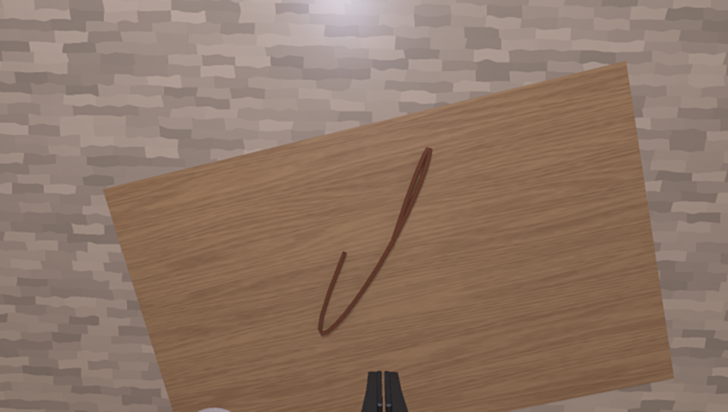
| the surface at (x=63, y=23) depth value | 392 mm |
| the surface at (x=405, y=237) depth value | 408 mm |
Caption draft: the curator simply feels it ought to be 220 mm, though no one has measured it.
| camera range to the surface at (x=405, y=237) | 408 mm |
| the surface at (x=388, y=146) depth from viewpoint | 397 mm |
